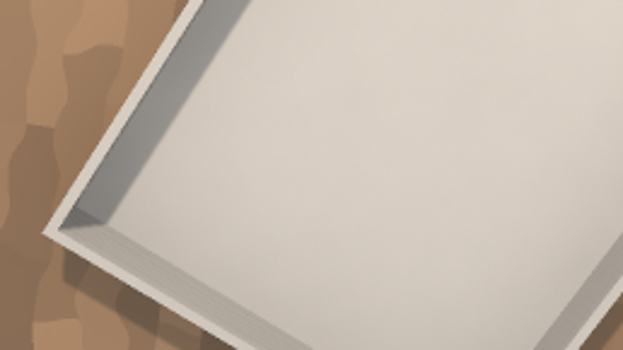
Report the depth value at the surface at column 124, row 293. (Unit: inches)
15.3 inches

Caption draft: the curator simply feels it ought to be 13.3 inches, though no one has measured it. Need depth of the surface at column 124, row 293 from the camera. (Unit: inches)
15.3 inches

